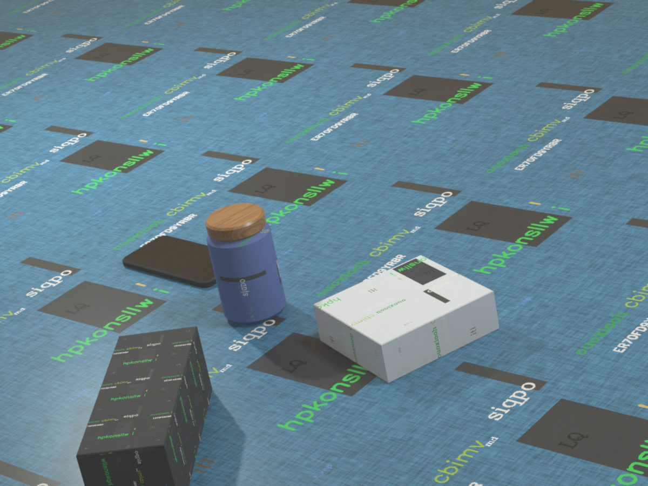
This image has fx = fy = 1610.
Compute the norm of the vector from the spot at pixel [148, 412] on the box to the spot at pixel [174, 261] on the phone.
about 43 centimeters
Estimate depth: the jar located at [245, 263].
about 159 centimeters
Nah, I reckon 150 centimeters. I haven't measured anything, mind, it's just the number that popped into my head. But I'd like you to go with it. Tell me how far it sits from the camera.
about 159 centimeters
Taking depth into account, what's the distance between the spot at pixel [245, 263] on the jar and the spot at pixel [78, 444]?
about 25 centimeters
